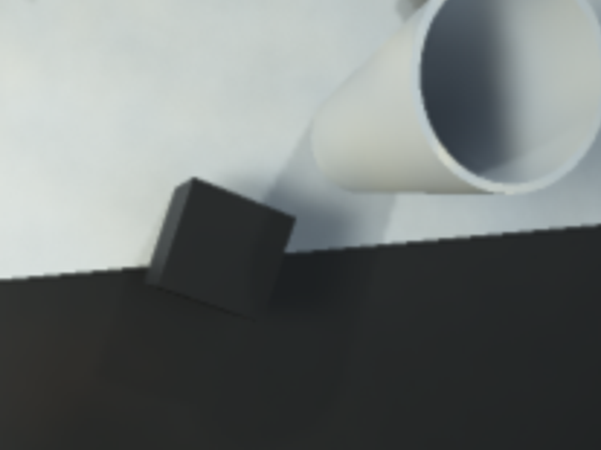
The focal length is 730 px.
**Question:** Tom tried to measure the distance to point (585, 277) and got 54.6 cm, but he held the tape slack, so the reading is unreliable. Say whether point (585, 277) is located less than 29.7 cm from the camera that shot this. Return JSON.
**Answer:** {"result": false}

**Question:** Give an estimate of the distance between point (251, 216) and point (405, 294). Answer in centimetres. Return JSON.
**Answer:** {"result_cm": 10.6}

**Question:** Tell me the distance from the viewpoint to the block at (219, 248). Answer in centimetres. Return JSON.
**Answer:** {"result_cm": 28}

